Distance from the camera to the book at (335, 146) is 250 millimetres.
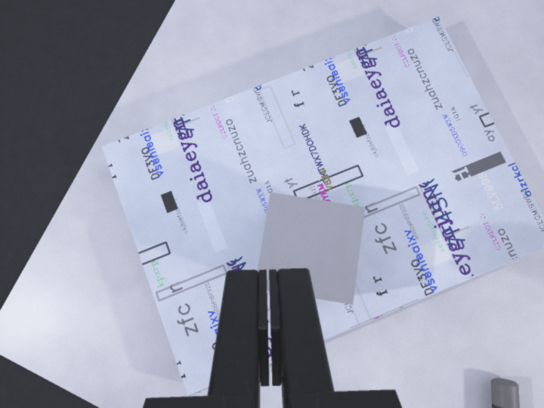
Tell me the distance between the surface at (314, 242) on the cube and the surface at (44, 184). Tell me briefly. 197 millimetres
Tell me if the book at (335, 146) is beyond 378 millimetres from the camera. nope
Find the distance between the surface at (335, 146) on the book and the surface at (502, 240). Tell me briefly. 115 millimetres
